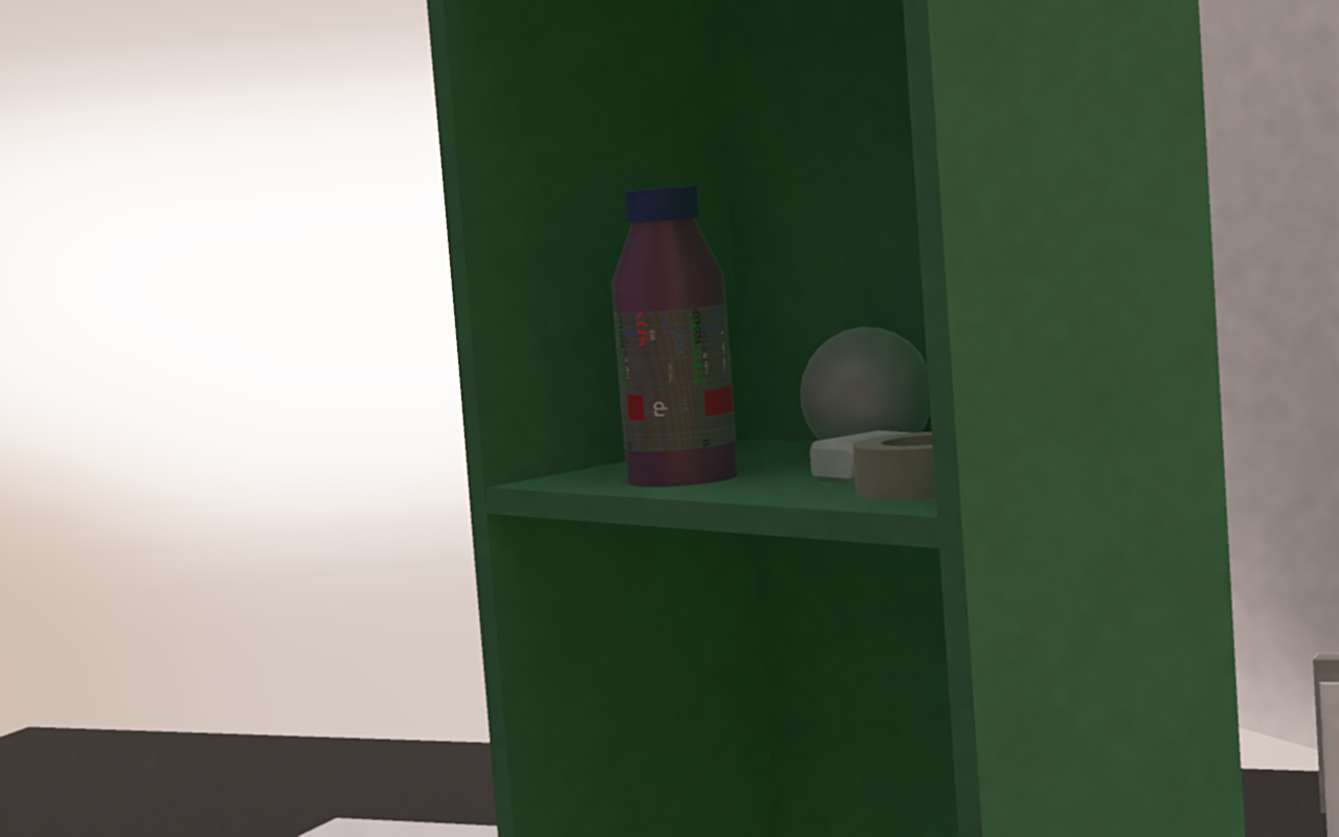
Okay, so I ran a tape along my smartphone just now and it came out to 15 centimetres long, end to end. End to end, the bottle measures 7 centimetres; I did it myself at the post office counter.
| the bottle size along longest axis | 7 centimetres |
